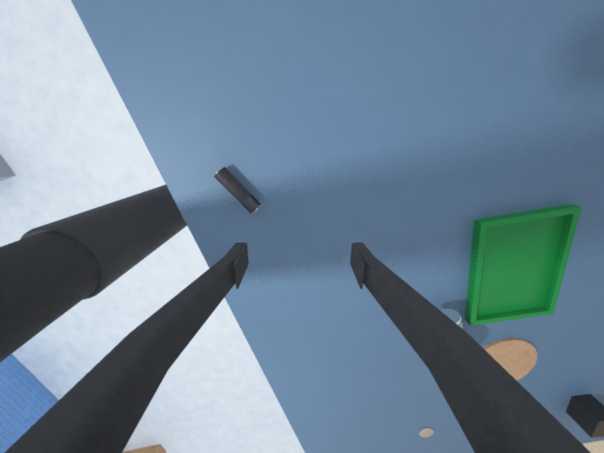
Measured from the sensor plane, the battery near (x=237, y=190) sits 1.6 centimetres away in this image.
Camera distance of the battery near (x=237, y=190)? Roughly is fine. About 22 centimetres, going by the photo. Is 1.6 centimetres a typo?
